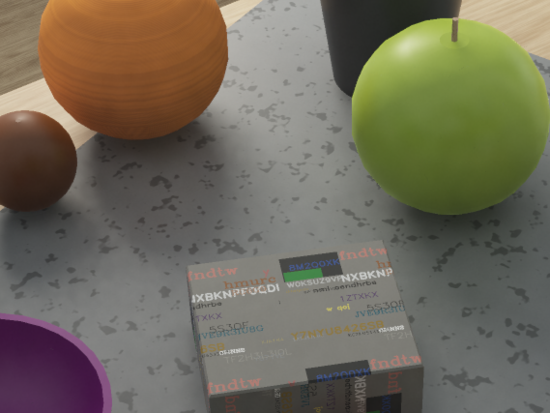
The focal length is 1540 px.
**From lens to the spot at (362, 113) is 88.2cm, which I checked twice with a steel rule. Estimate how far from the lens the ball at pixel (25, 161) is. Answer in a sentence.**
The depth is 89.7cm.

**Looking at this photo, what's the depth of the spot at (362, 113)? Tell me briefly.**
88.2cm from the camera.

